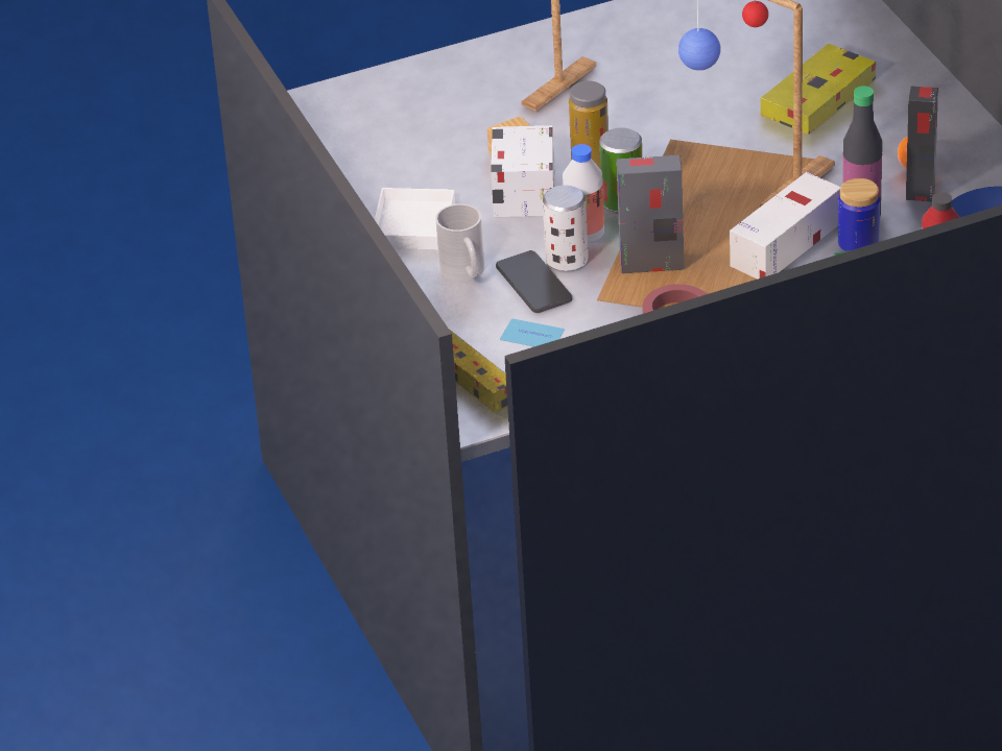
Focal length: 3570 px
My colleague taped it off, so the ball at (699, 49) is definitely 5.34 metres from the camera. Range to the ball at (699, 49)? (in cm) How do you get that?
Distance ≈ 534.0 cm (as stated)
Answer: 534.0 cm
